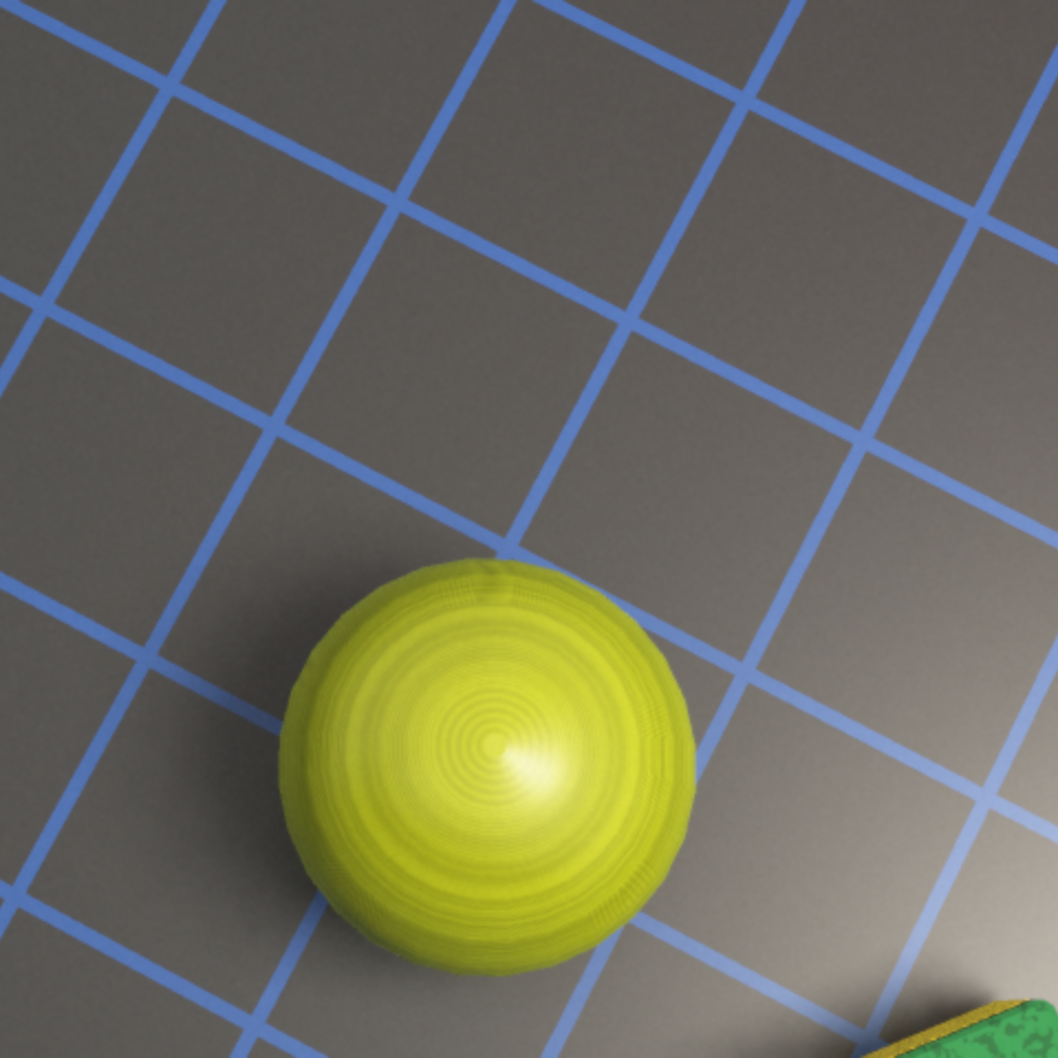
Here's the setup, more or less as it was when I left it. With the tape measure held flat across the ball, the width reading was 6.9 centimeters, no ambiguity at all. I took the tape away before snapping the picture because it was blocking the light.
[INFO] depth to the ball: 43.1 centimeters.
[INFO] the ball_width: 6.9 centimeters.
